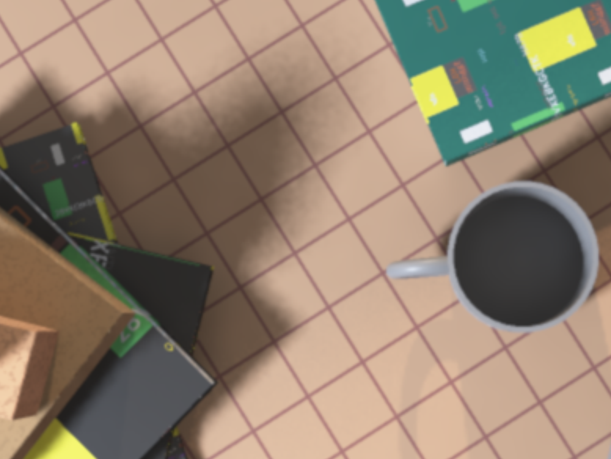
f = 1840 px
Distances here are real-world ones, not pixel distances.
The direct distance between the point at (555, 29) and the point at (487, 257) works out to 5.7 inches.
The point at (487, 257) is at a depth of 44.4 inches.
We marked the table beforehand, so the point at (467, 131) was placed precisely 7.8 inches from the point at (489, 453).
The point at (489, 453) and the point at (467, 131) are 7.8 inches apart.
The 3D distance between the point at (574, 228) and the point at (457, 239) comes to 2.8 inches.
